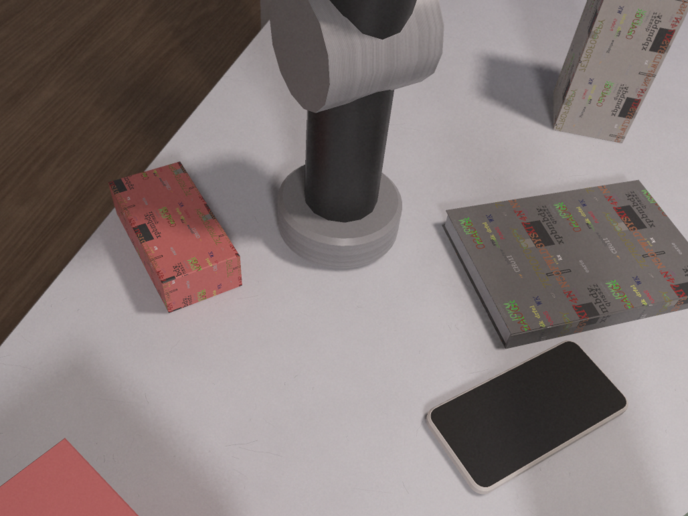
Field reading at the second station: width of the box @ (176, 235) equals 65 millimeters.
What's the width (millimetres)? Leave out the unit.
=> 65
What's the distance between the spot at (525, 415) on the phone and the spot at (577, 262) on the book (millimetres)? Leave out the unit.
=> 156
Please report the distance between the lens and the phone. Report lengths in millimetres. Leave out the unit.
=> 479
